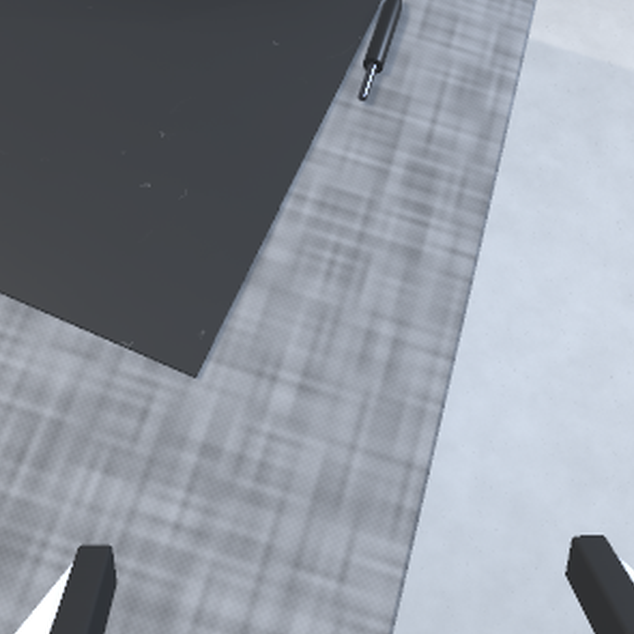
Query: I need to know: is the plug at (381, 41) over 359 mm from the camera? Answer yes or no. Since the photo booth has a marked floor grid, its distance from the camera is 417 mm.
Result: Yes.
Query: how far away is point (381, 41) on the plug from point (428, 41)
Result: 34 mm.
